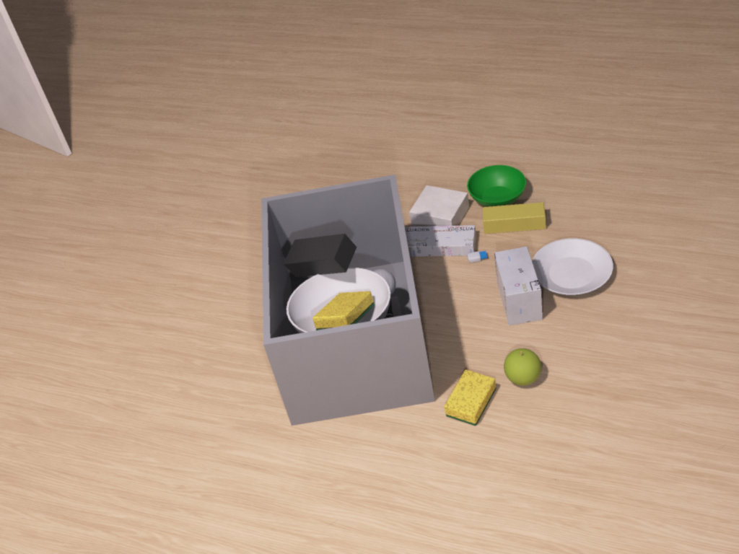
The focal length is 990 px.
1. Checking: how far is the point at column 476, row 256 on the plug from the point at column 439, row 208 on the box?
15 cm
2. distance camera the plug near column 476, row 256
199 cm
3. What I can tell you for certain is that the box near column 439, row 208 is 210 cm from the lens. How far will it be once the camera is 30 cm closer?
180 cm
